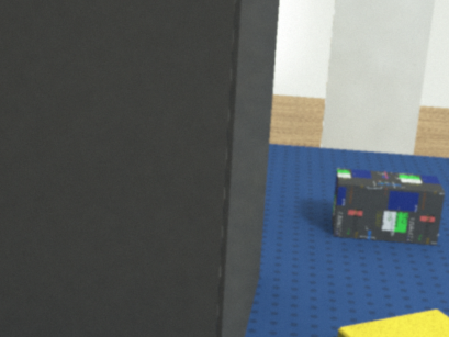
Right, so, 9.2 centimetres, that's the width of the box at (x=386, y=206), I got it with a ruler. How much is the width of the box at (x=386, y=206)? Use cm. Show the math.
True span = 9.2 cm (as stated)
No estimate is needed, so the answer is 9.2 cm.
